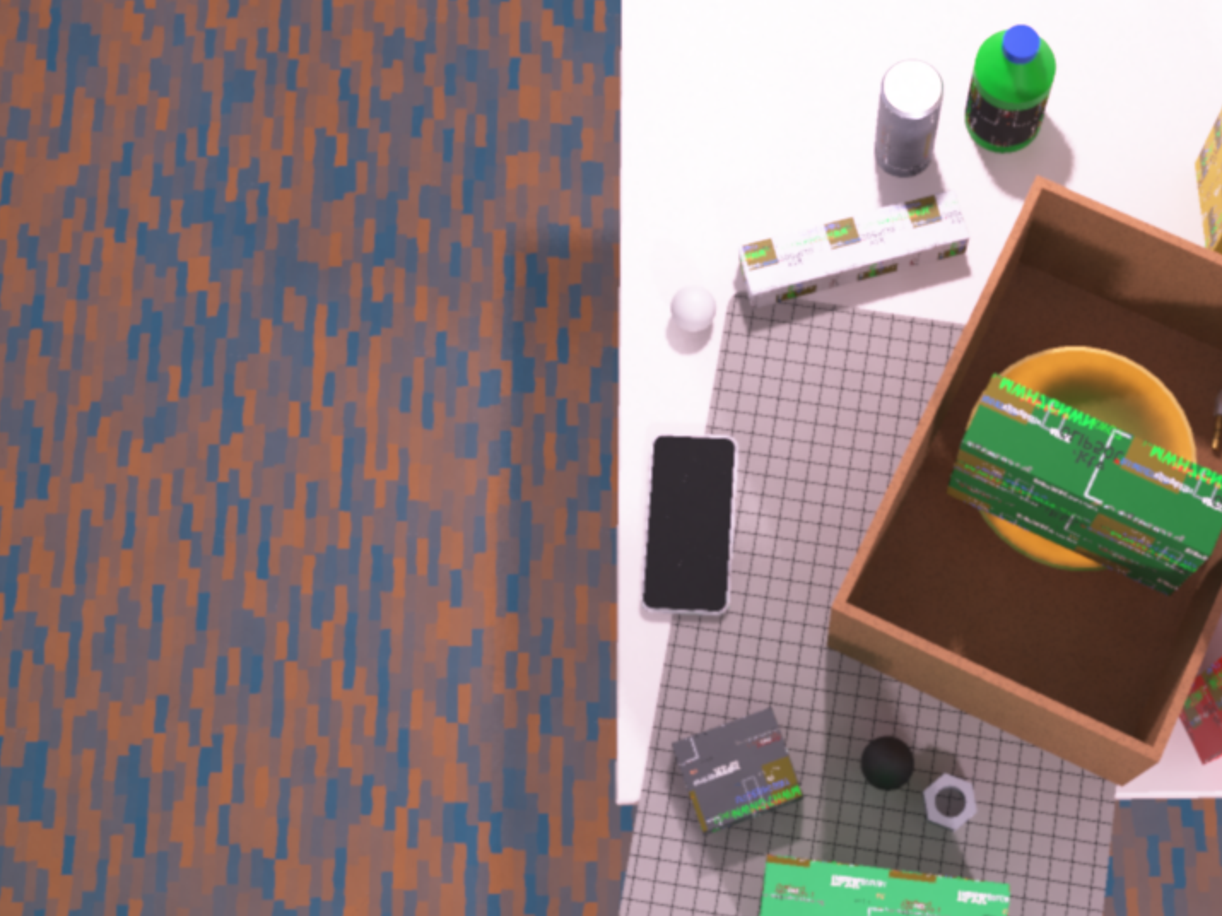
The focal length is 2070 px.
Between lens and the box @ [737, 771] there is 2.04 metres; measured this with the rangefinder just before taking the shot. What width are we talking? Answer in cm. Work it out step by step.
Distance from the camera = 204.0 cm (as stated)
Edge pixels: (688, 789), (787, 753)
Span in the image = √((787 − 688)² + (789 − 753)²) = 105 px
Real span = distance from the camera × span in the image / focal length = 204.0 × 105 / 2070 = 10.3 cm
